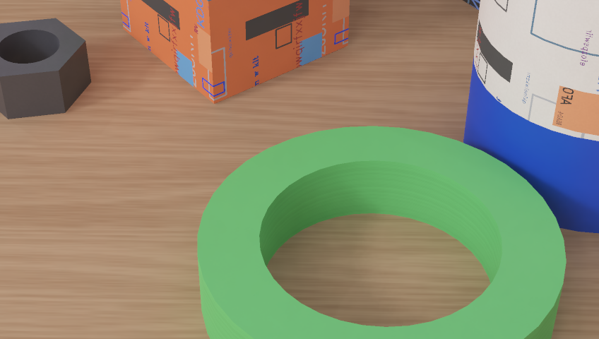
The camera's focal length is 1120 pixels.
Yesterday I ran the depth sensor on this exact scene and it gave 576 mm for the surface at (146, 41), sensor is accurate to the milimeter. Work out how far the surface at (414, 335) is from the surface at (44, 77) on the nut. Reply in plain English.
It comes to 231 mm.
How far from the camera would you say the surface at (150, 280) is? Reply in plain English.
450 mm.
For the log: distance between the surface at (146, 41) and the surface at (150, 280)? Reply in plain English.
I get 169 mm.
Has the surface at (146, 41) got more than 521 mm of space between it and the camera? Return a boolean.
True
